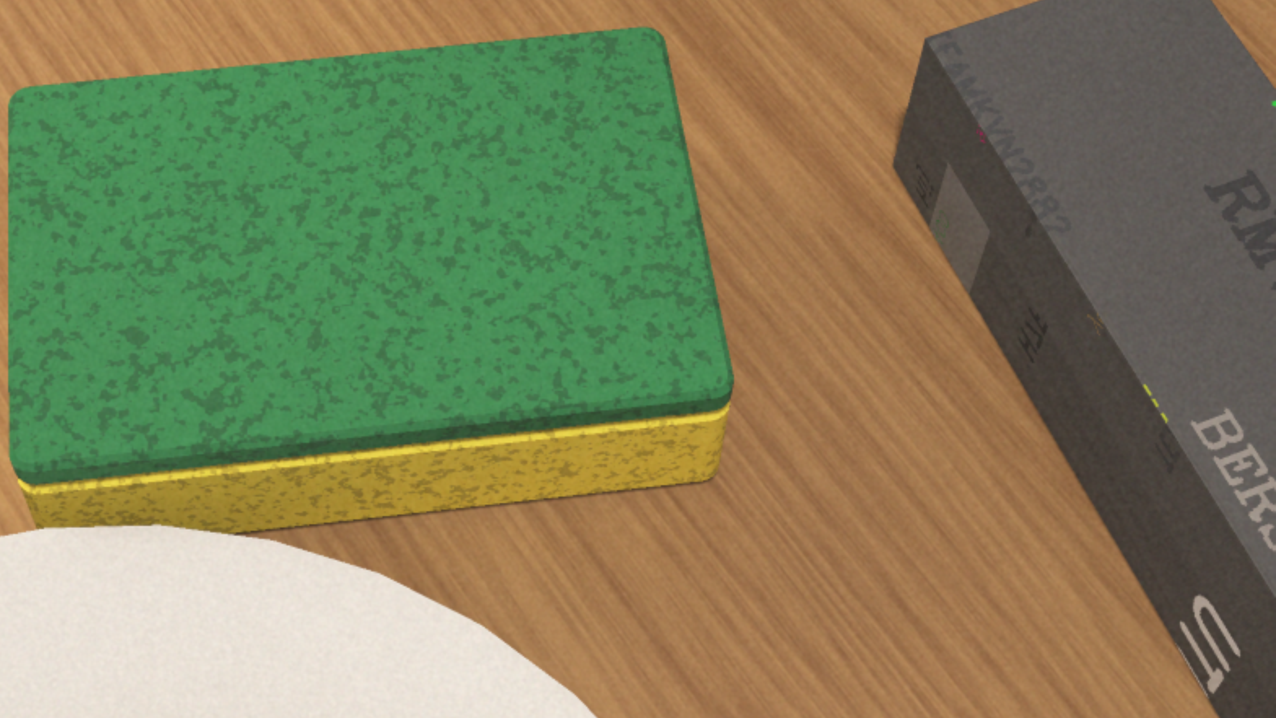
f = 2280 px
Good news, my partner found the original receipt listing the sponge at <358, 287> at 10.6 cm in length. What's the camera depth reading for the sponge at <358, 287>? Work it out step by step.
Physical span ≈ 10.6 cm (given)
Opposite edges: (9, 321), (708, 253)
Apparent span = √((708 − 9)² + (321 − 253)²) = 702 px
Distance from the camera = focal length × physical span / apparent span = 2280 × 10.6 / 702 = 34.4 cm
